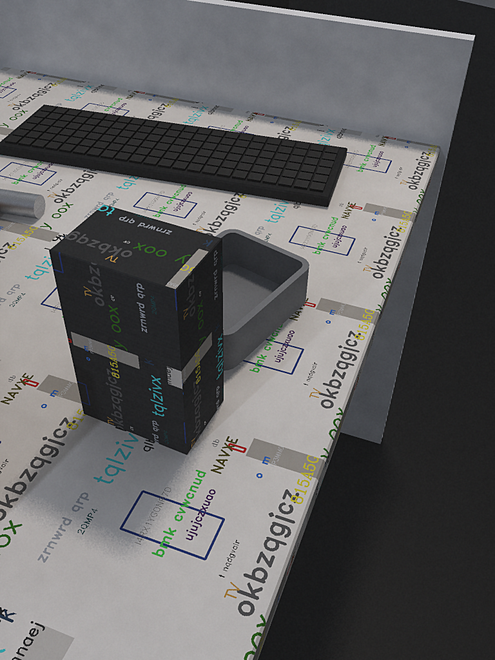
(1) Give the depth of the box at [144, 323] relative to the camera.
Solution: about 46.5 centimeters
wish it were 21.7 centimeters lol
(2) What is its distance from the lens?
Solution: about 46.5 centimeters
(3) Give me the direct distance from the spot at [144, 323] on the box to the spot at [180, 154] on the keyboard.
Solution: about 46.5 centimeters
